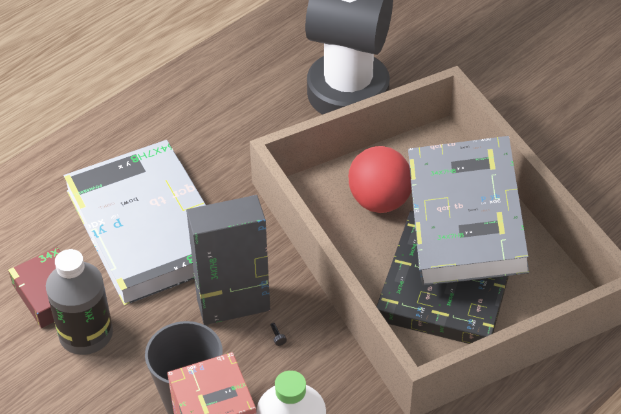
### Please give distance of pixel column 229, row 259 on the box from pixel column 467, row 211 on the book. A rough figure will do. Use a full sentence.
The distance from pixel column 229, row 259 on the box to pixel column 467, row 211 on the book is 0.3 m.

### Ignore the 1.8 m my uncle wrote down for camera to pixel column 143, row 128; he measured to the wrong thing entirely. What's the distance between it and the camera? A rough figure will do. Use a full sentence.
The distance from the camera to pixel column 143, row 128 is 1.7 m.

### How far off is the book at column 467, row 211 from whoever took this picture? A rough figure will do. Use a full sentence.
In camera coordinates, the book at column 467, row 211 has a depth of 1.5 m.

